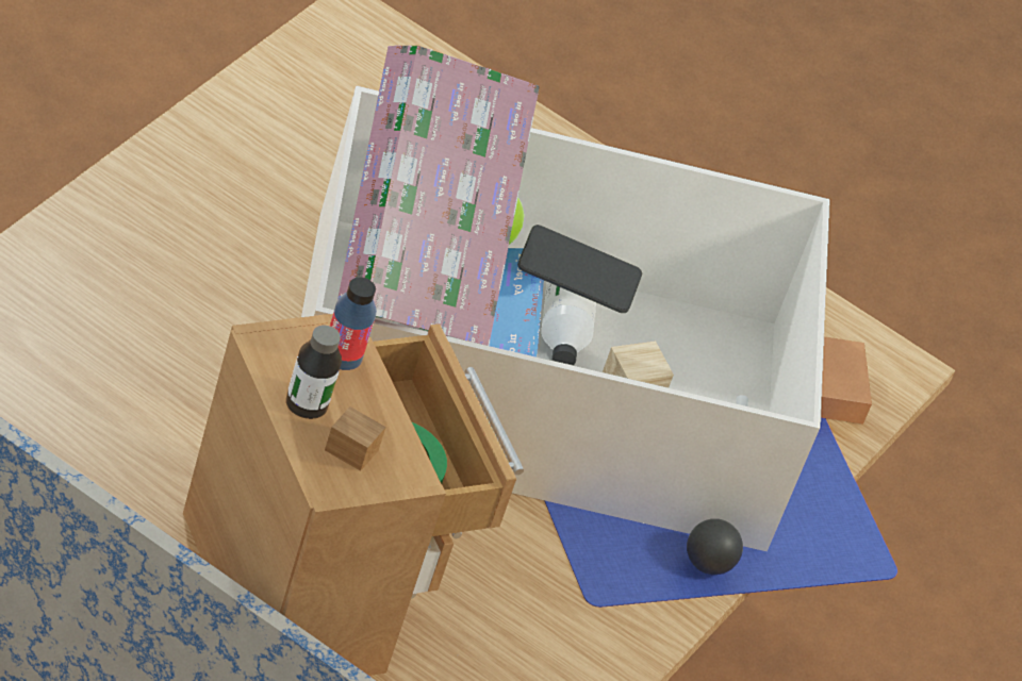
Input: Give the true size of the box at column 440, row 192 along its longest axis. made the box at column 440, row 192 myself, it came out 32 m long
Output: Roughly 32 cm. The 32 m figure must have the wrong number or unit.
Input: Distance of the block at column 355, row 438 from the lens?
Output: 407 cm
